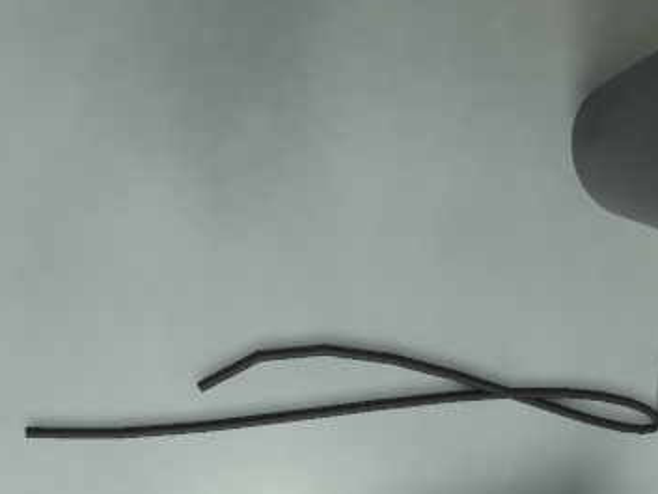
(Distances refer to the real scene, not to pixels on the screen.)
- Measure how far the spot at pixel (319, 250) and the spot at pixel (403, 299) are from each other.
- around 37 millimetres
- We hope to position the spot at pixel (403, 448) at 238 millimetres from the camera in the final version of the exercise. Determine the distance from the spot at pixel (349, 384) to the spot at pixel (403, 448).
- around 36 millimetres
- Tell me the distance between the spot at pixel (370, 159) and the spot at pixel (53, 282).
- around 132 millimetres
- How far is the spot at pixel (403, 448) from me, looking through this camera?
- around 241 millimetres
